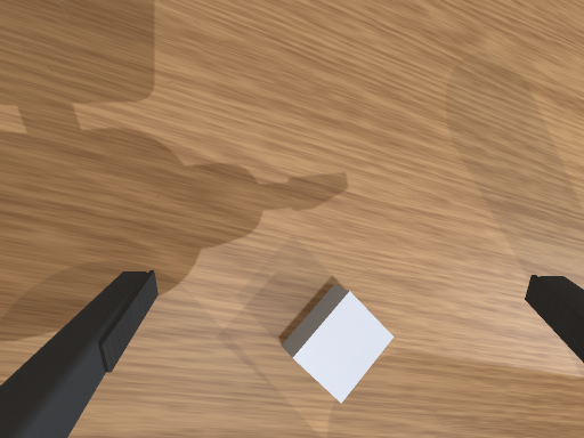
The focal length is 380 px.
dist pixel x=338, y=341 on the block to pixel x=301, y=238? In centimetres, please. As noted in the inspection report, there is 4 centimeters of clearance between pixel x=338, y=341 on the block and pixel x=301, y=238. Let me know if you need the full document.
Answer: 4 centimeters
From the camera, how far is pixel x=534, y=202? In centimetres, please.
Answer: Depth: 19 centimeters.
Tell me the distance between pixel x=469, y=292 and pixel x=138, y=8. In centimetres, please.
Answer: Straight line: 17 centimeters.
